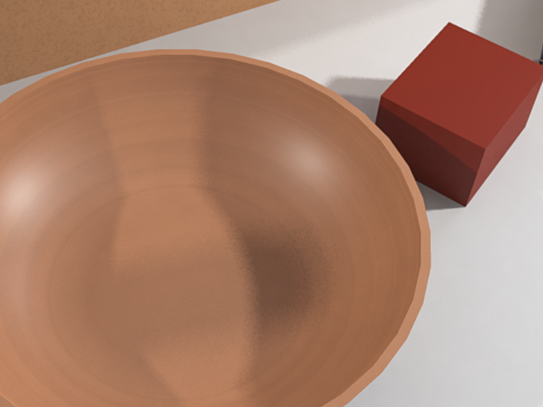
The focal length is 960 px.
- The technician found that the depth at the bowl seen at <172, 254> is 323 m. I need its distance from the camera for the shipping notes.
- 323 m can't be right. It looks like about 323 millimeters.
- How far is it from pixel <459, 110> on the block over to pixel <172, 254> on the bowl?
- 112 millimeters.
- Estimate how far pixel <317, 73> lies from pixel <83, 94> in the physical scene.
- 103 millimeters.
